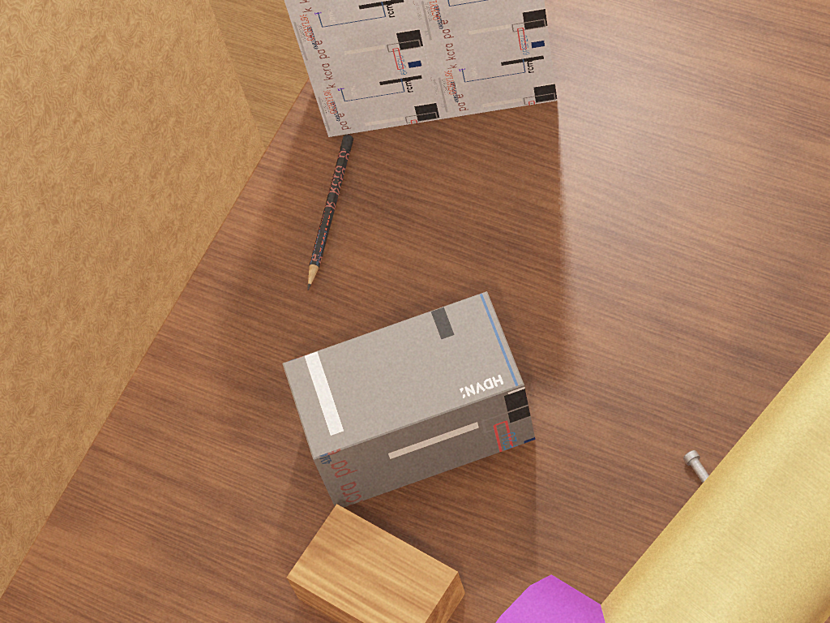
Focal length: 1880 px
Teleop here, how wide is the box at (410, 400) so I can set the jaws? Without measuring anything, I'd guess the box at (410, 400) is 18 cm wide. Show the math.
Depth: about 108.2 cm
Edges: (306, 437), (515, 364)
Apparent span = sqrt((515 - 306)^2 + (437 - 364)^2) = 221 px
Physical span = depth * apparent span / focal length = 108.2 * 221 / 1880 = 12.7 cm
